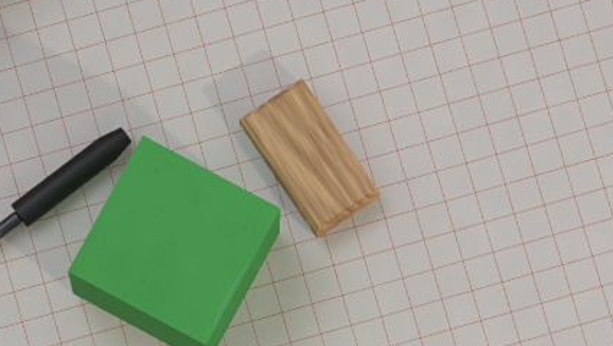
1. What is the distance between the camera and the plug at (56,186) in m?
Approximately 1.43 m.
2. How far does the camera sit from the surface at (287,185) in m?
Approximately 1.43 m.
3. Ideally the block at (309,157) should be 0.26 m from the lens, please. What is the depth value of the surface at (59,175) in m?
Approximately 1.43 m.
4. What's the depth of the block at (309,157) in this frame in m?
Approximately 1.43 m.
